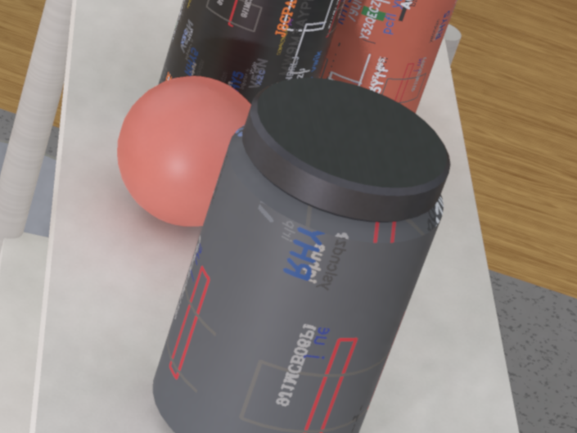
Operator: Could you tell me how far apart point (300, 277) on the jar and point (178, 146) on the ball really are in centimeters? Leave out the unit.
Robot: 16.3
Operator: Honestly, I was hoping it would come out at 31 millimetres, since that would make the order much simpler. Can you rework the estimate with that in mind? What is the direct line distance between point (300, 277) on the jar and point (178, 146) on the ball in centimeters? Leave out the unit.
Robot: 16.3
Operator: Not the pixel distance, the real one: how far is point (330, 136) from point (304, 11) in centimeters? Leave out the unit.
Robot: 20.4
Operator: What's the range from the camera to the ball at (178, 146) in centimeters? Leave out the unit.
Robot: 96.8
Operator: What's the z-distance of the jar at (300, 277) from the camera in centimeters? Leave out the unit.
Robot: 82.2
